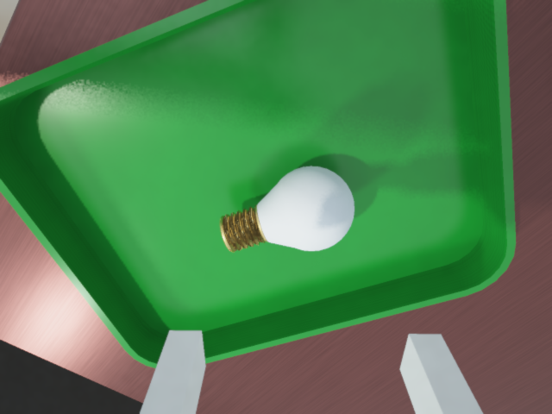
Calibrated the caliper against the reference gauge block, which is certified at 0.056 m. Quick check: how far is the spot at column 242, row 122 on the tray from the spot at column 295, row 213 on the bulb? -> about 0.071 m
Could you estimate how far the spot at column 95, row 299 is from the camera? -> about 0.252 m
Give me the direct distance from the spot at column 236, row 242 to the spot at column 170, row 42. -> about 0.125 m
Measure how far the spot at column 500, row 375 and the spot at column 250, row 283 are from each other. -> about 0.27 m
